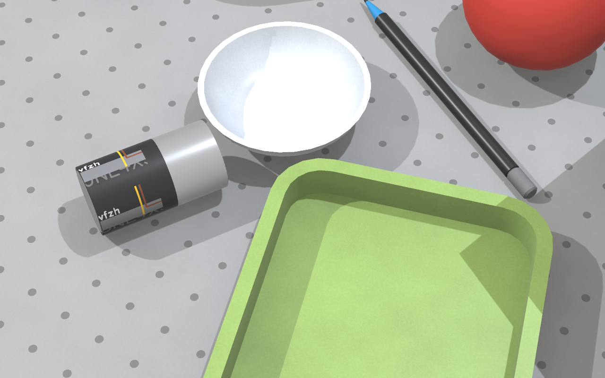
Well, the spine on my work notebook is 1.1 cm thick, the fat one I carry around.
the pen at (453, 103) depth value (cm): 52.5
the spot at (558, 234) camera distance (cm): 48.9
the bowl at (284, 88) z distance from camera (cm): 53.6
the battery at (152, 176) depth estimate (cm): 47.3
